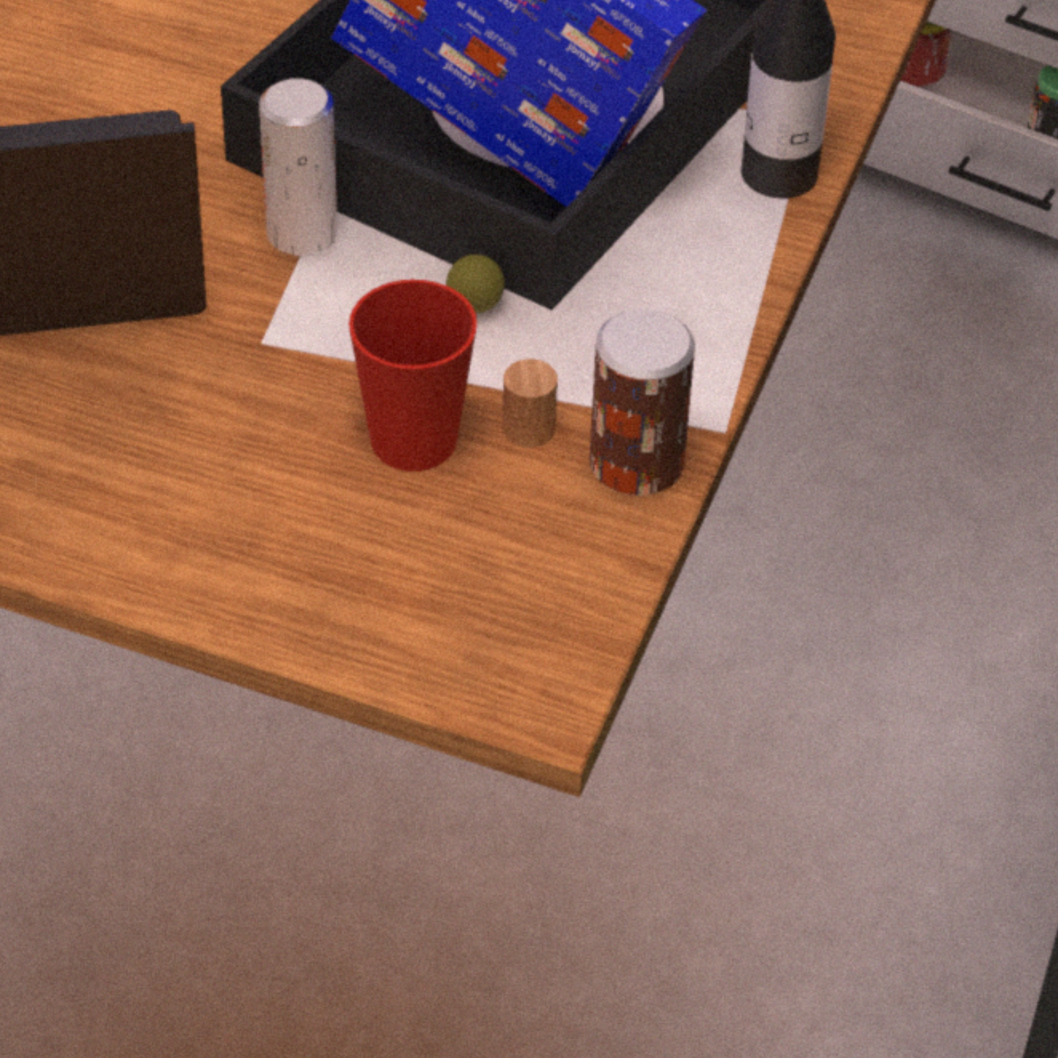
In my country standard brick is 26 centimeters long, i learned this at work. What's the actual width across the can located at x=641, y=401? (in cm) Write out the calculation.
Depth ≈ 184.7 cm
Endpoints: (594, 399), (689, 404)
Apparent size = √((689 − 594)² + (404 − 399)²) = 95 px
Focal length ≈ 2760 px
Physical size = depth × apparent size ÷ focal length = 184.7 × 95 ÷ 2760 = 6.4 cm
